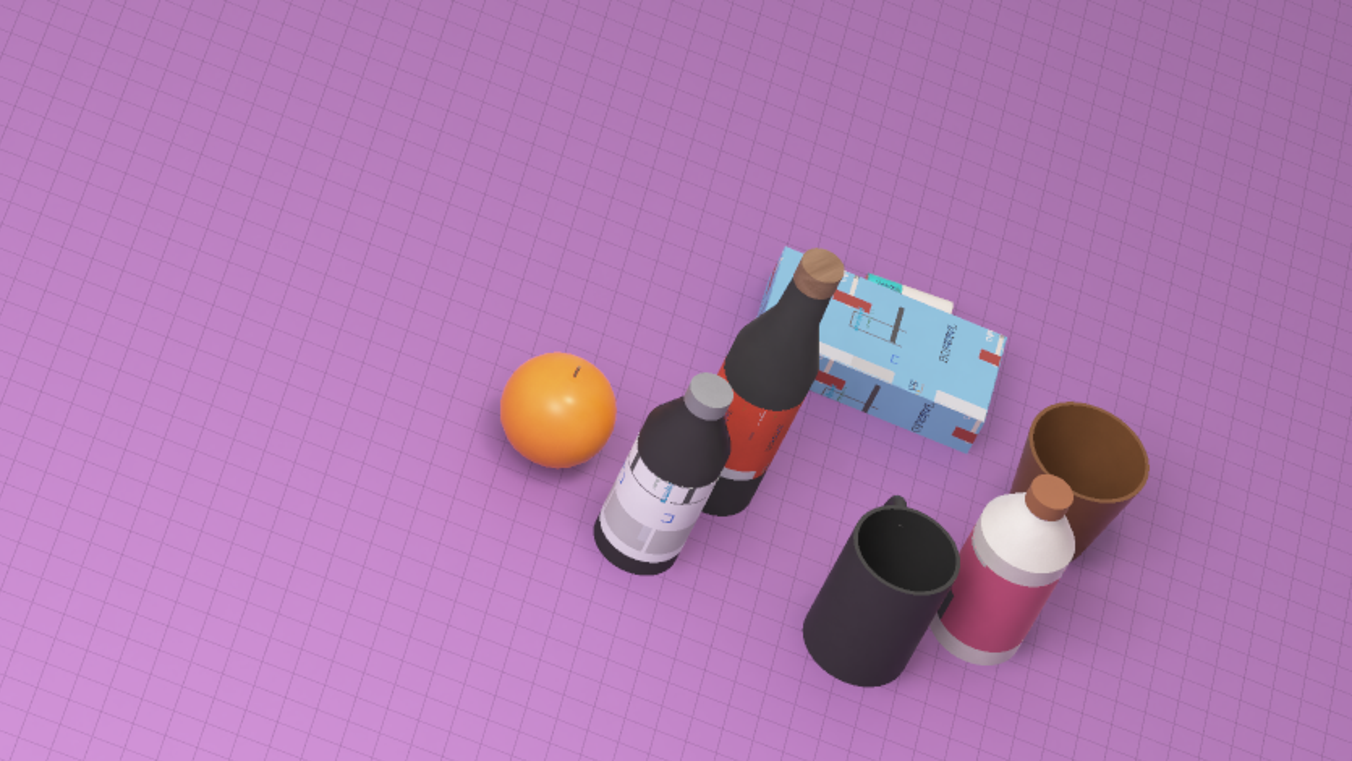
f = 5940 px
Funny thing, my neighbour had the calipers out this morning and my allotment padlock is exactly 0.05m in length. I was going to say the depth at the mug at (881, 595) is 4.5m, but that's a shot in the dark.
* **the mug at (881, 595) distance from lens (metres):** 3.95
